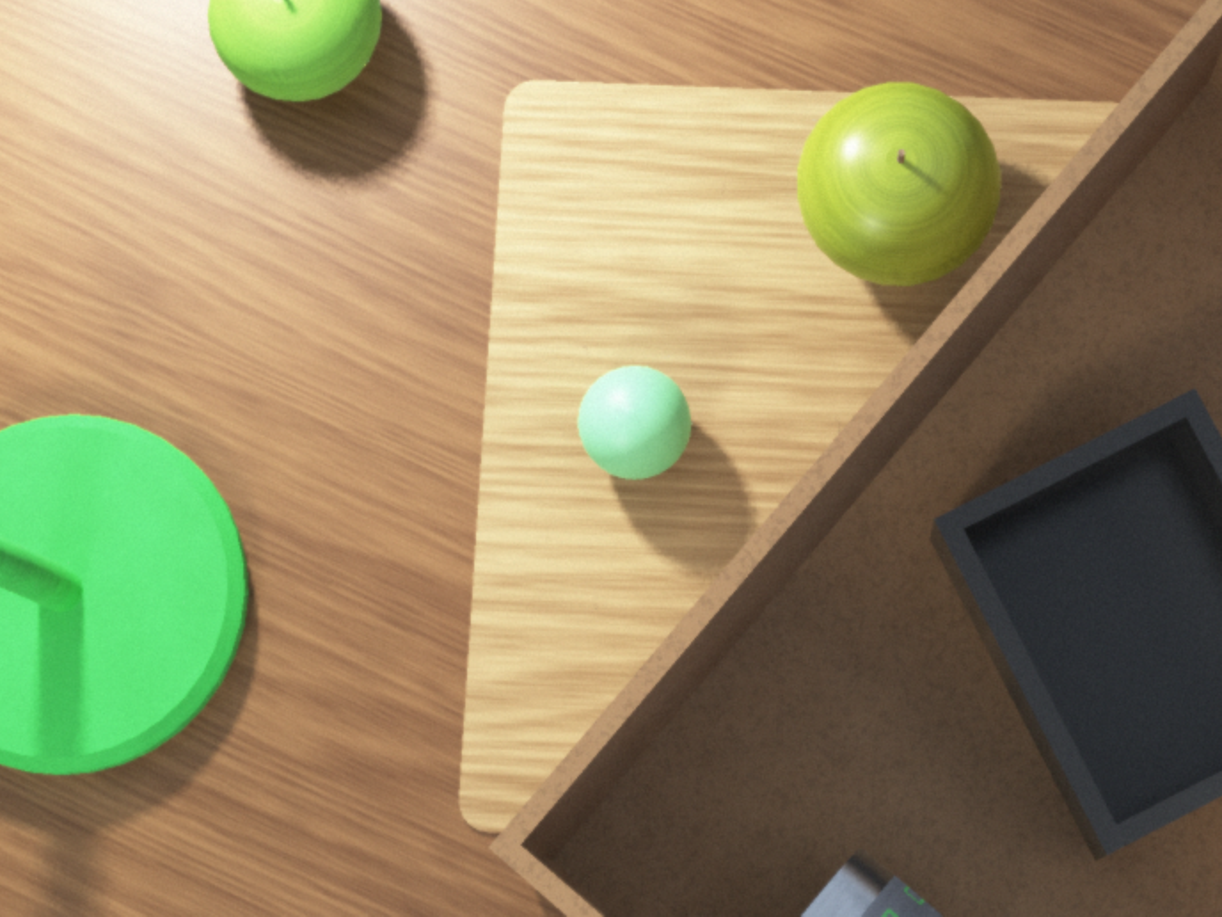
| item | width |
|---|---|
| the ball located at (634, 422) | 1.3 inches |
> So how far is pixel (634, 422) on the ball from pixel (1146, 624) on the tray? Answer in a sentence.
I get 6.5 inches.
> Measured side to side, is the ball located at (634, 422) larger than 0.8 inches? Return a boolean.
true
